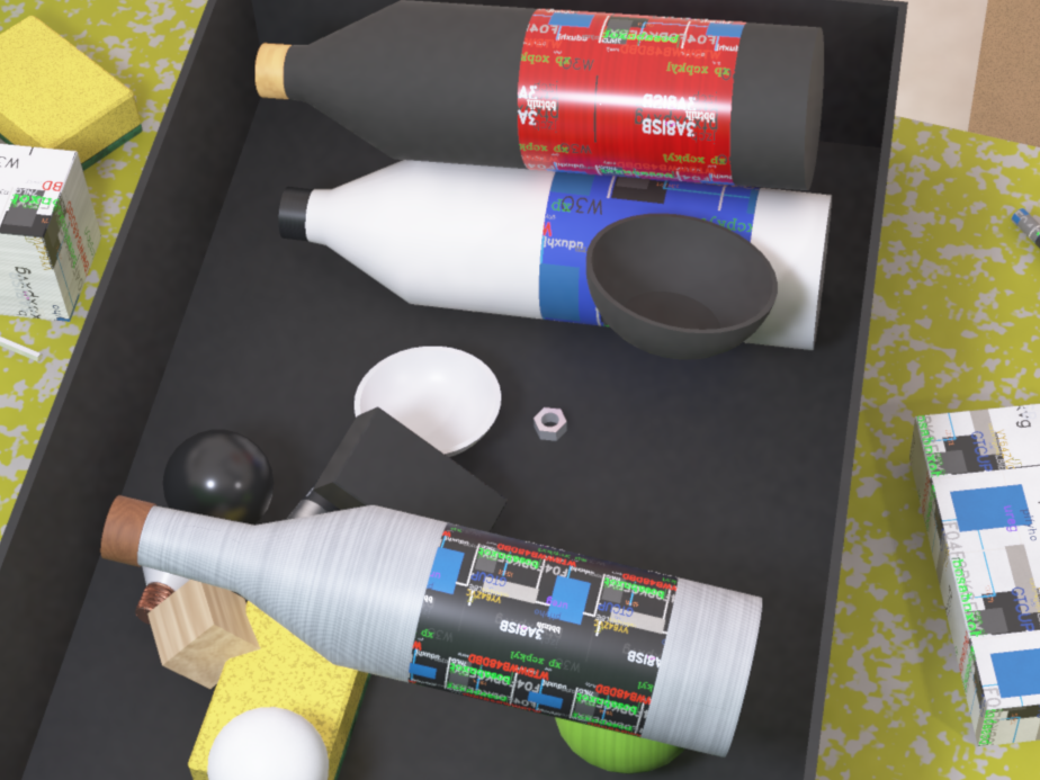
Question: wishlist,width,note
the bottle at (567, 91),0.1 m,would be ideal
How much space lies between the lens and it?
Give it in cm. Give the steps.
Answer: Actual size ≈ 8.6 cm
Edges: (533, 169), (544, 10)
Size in the image = √((544 − 533)² + (169 − 10)²) = 159 px
Focal length ≈ 2320 px
Depth = focal length × actual size / size in the image = 2320 × 8.6 / 159 = 125.5 cm
